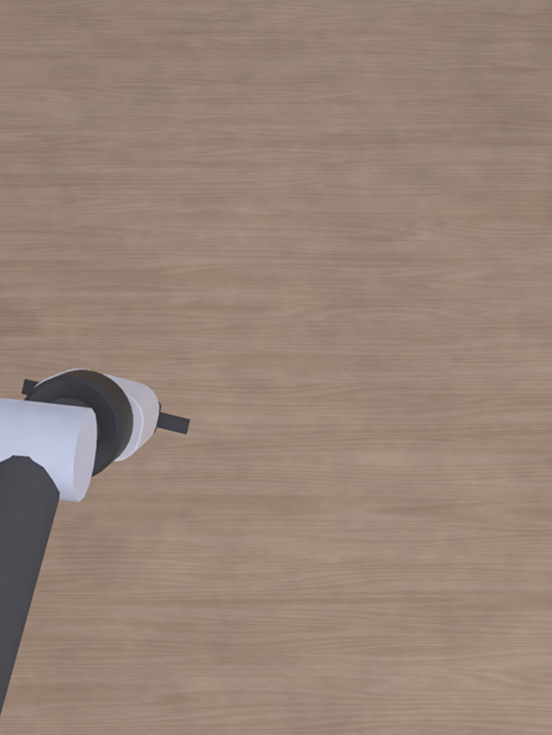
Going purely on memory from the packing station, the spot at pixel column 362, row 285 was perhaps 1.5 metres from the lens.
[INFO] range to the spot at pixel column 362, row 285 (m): 1.076
